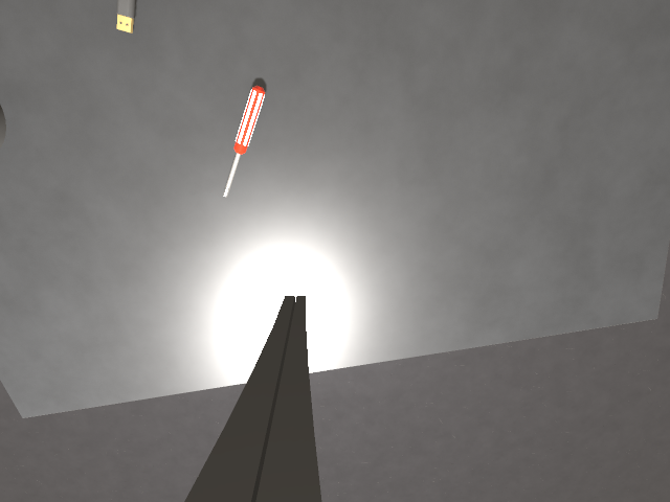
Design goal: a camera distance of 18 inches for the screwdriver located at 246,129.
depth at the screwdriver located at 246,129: 15 inches.
